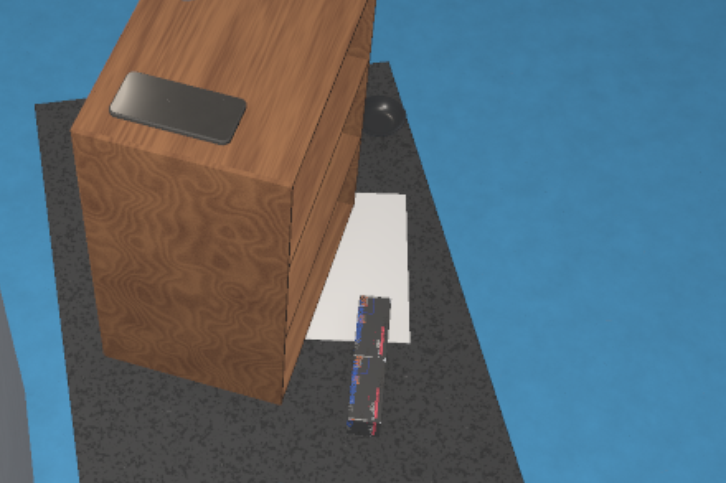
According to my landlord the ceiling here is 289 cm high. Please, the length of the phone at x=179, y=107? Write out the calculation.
Depth ≈ 160.6 cm
Opposite edges: (118, 93), (238, 123)
Size in the image = √((238 - 118)² + (123 - 93)²) = 124 px
Focal length ≈ 1390 px
Actual size = depth · size in the image / focal length = 160.6 · 124 / 1390 = 14.3 cm
